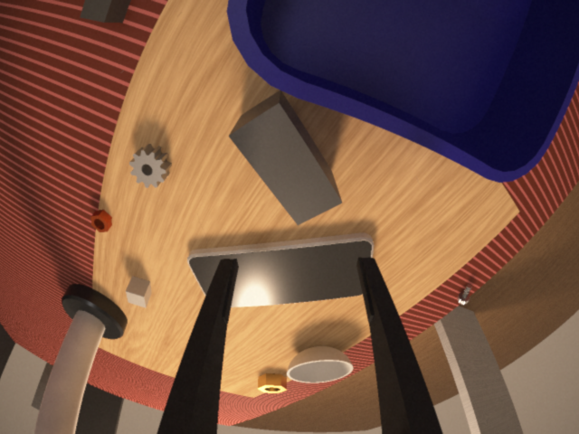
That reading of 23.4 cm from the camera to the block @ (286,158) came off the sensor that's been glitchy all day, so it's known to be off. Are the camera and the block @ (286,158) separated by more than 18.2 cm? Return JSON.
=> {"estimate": false}
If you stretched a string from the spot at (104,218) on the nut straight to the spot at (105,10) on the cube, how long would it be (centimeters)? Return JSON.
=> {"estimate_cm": 14.6}
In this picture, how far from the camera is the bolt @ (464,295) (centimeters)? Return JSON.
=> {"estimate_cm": 23.8}
